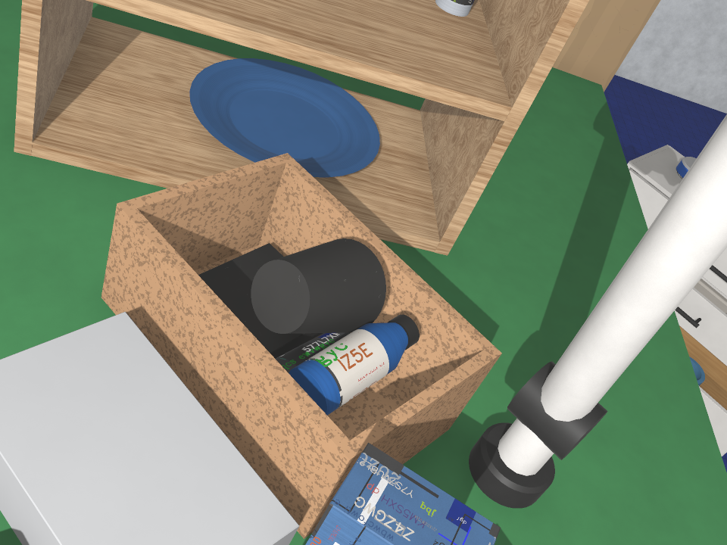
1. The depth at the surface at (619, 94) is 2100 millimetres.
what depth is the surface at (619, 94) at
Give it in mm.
The surface at (619, 94) has a depth from the camera of 2100 millimetres.
